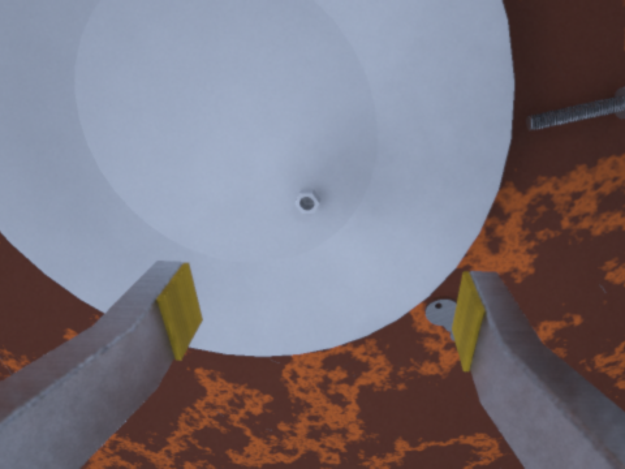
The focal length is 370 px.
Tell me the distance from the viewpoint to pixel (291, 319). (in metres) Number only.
0.193
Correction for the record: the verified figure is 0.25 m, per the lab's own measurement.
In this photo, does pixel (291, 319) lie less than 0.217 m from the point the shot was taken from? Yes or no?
no
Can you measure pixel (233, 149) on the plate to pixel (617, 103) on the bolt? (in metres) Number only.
0.196
